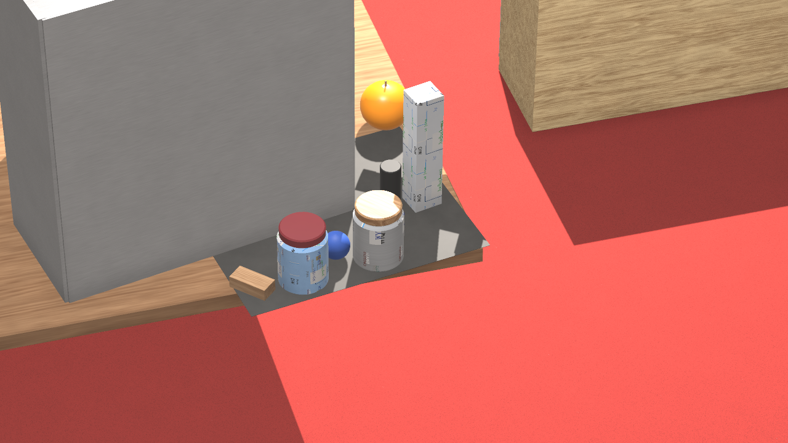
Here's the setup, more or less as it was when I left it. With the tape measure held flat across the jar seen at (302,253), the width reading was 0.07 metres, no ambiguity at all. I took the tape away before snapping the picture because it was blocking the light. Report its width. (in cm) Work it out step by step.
Physical span = 7.0 cm, as given
No estimate is needed, so the answer is 7.0 cm.
